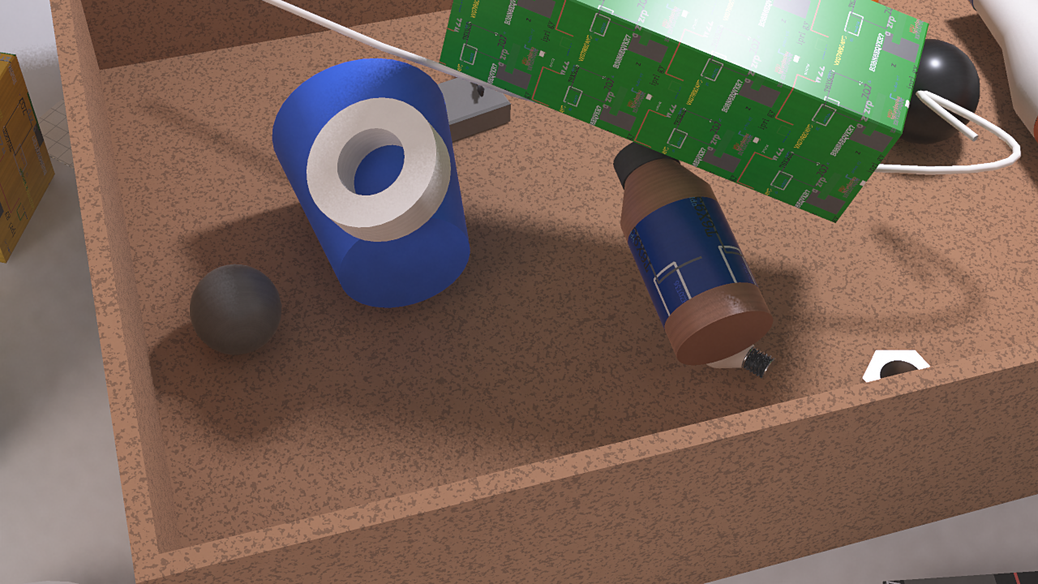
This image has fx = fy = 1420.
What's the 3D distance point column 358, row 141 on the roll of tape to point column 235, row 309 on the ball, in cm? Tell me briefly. About 9.6 cm apart.
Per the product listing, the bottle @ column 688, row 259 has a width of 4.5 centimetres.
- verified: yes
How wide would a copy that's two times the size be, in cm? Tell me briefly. It works out to 9 cm.
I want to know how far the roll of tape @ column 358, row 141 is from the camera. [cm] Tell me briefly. 63.3 cm from the camera.
